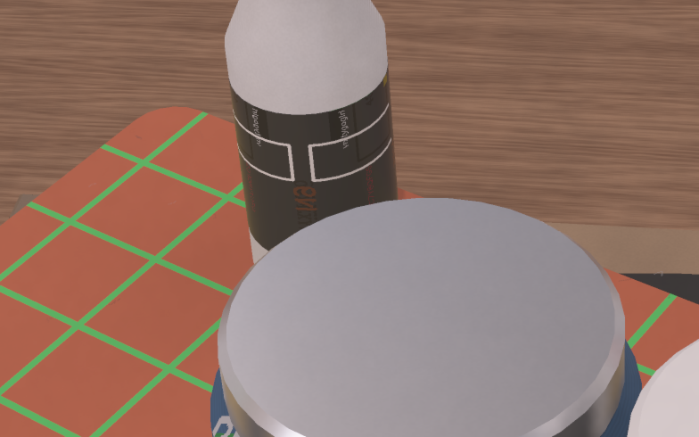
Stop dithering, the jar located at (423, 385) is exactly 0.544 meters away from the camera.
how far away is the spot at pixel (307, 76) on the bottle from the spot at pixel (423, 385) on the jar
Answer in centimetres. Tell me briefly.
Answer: 27.2 cm
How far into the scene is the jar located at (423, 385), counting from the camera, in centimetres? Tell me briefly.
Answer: Depth: 54.4 cm.
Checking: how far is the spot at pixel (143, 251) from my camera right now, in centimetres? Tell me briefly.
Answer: 89.9 cm.
